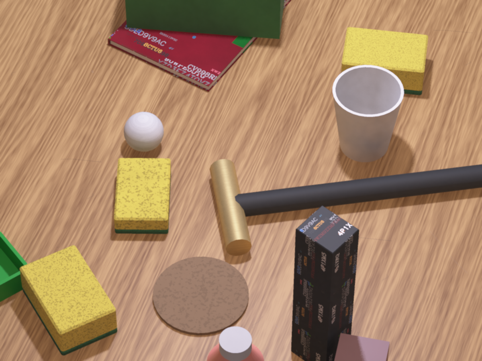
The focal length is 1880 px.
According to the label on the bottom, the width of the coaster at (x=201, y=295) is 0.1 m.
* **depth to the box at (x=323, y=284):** 1.81 m
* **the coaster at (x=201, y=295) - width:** 0.1 m
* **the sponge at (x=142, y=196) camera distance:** 2.03 m
